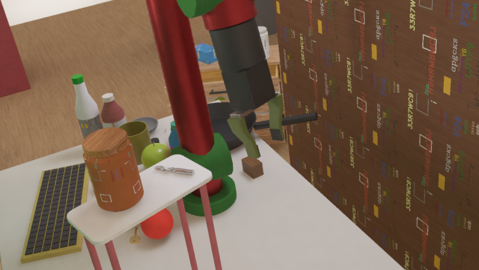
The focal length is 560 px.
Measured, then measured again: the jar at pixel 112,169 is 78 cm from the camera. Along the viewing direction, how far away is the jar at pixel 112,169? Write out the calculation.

Depth = 78.0 cm (given)
There's nothing to calculate: the depth is 78.0 cm.
